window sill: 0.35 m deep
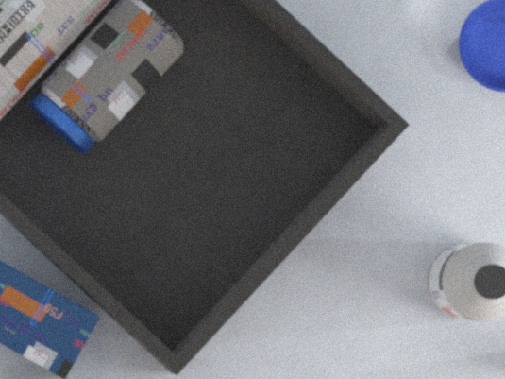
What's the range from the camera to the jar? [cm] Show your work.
Actual size: about 7.1 cm
Endpoints: (78, 46), (137, 101)
Size in the image = sqrt((137 - 78)^2 + (101 - 46)^2) = 81 px
Focal length: about 3210 px
Distance from the camera = focal length * actual size / size in the image = 3210 * 7.1 / 81 = 281.4 cm
